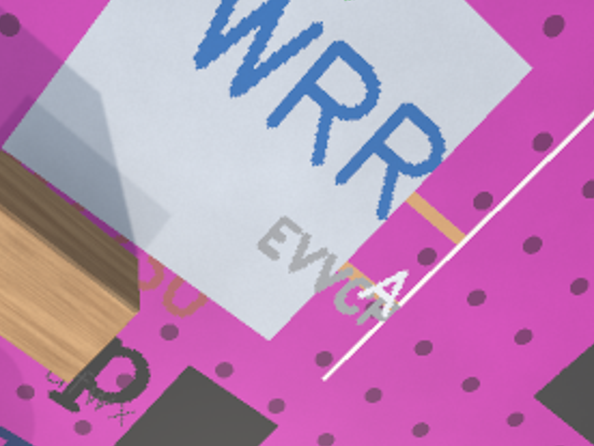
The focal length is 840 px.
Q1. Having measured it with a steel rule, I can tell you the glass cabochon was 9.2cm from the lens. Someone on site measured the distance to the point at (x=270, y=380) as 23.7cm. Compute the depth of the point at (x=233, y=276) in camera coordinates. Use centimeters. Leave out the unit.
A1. 22.3

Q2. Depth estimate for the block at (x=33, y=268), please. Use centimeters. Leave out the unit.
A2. 18

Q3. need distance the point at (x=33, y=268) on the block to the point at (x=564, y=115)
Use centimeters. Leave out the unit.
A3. 13.5

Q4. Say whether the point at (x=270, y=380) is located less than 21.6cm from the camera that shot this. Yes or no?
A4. No.

